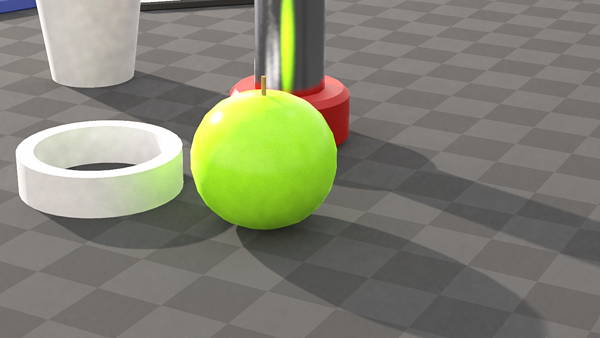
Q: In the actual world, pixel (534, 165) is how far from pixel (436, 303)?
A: 20 cm
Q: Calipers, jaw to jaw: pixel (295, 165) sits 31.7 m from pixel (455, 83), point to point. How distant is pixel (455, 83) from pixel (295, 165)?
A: 31.7 m can't be right. It looks like about 31.7 cm.
